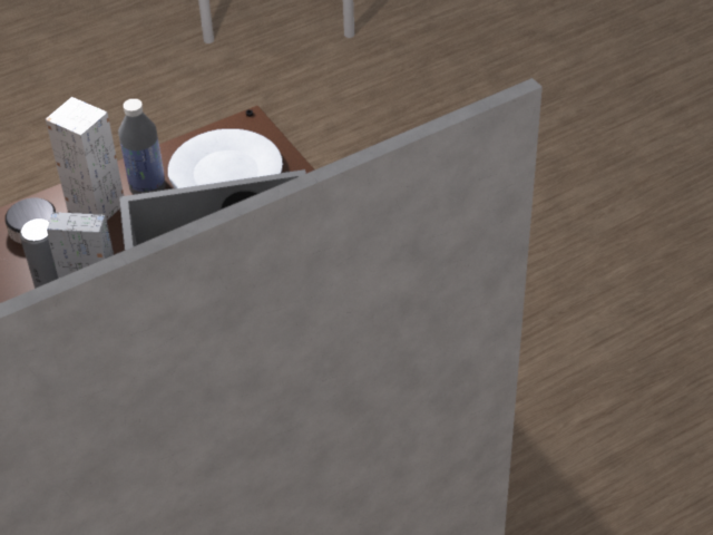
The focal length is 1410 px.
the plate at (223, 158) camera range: 2.48 m
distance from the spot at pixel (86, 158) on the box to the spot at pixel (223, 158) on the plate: 0.29 m
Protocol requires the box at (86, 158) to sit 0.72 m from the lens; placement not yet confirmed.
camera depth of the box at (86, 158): 2.27 m
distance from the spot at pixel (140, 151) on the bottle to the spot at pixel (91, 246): 0.26 m
